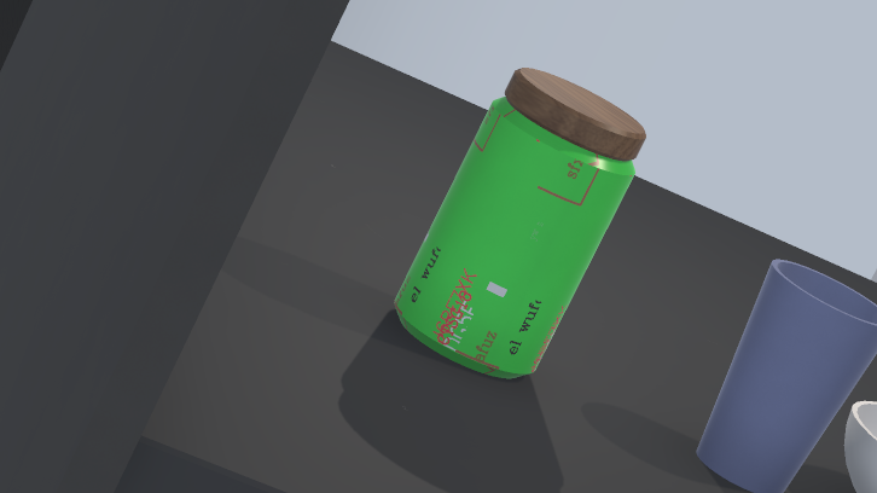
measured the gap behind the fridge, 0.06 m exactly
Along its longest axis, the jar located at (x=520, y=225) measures 0.14 m.
